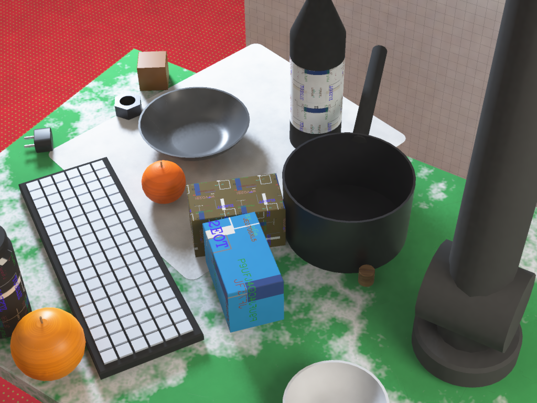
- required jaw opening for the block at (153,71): 48 mm.
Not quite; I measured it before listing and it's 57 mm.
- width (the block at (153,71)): 57 mm.
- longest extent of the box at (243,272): 166 mm.
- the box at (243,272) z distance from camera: 1309 mm.
